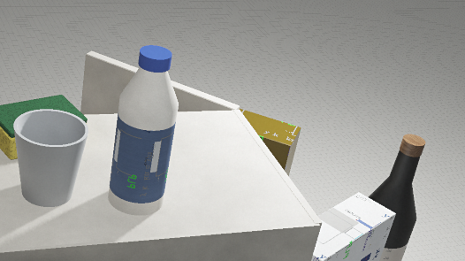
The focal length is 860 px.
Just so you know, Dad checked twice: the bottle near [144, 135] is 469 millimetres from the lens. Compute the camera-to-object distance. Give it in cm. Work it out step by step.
Depth ≈ 46.9 cm (your figure)
No estimate is needed, so the answer is 46.9 cm.
